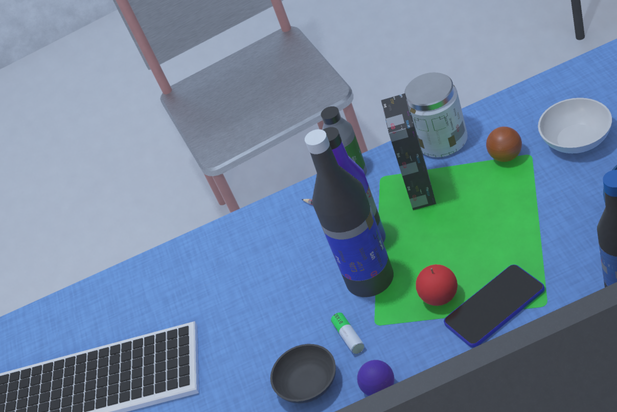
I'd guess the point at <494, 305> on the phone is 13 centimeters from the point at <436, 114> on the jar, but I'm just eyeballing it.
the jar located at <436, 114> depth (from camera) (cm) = 165
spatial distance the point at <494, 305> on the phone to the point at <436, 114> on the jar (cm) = 34
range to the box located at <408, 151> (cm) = 157
